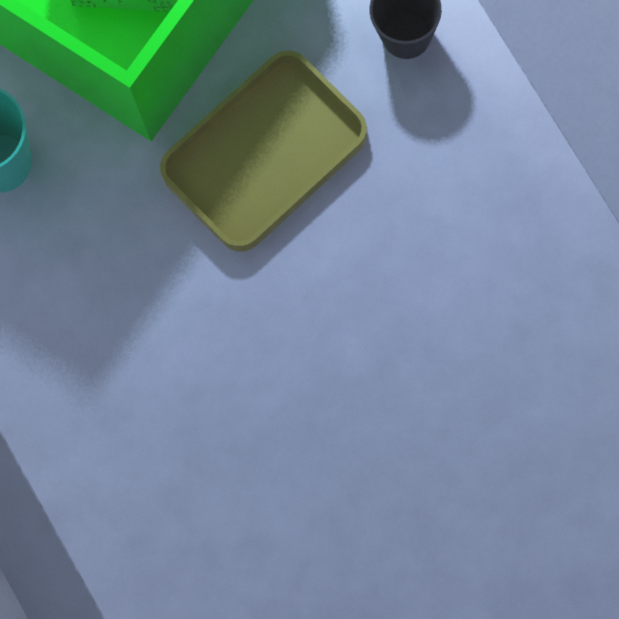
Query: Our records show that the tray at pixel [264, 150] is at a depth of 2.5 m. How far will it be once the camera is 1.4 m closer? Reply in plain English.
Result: That would be 1.1 m.
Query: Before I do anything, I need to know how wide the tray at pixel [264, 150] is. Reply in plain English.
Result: 0.15 m wide.
